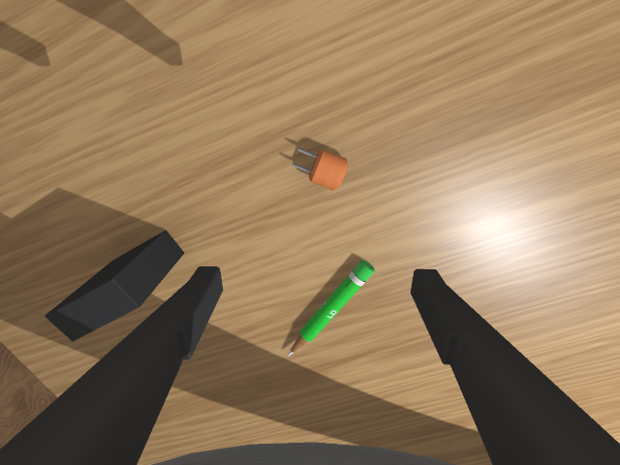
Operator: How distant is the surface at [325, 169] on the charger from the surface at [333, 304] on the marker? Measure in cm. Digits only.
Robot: 13.3
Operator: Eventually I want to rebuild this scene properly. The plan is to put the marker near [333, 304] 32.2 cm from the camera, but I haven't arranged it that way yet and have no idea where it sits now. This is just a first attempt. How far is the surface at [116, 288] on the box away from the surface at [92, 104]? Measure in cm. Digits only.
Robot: 14.8
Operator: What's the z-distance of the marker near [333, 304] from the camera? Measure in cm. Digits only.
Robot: 30
